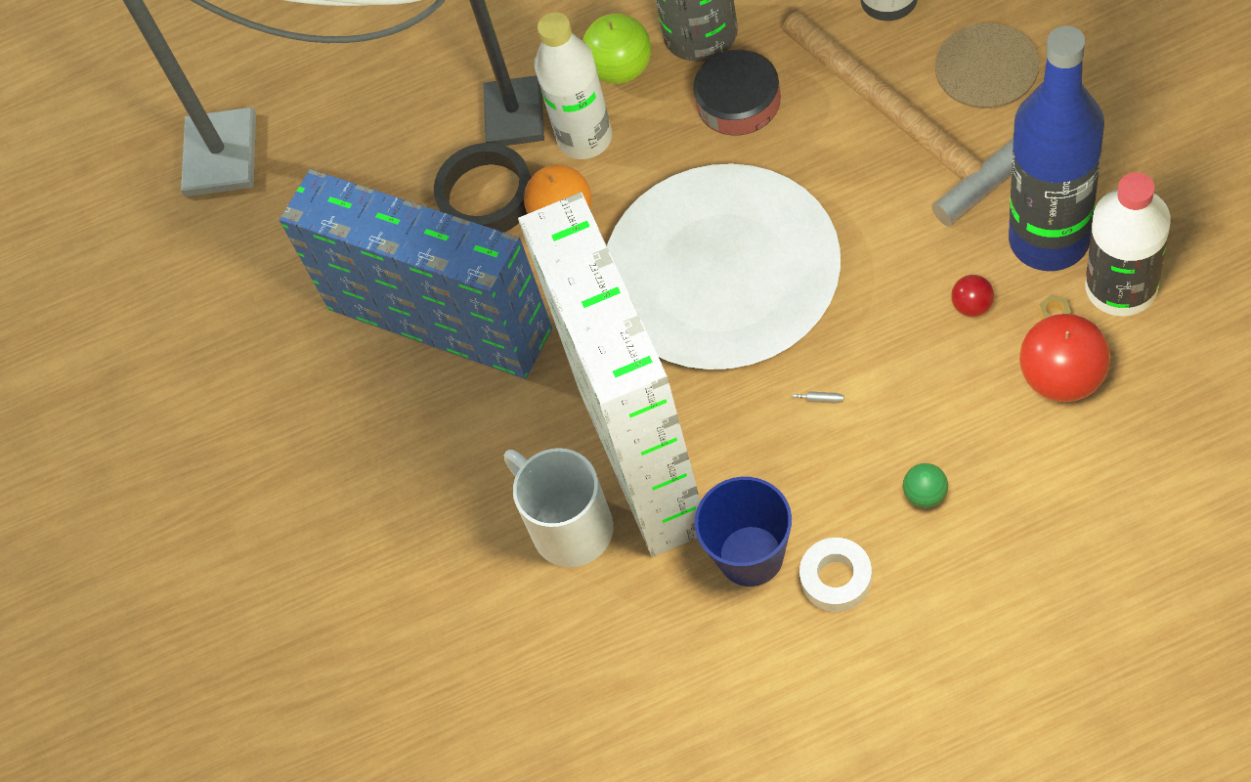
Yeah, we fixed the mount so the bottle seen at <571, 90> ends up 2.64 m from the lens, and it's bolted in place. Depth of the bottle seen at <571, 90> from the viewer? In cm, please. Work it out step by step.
Depth ~ 264.0 cm, as given
So the depth is 264.0 cm.
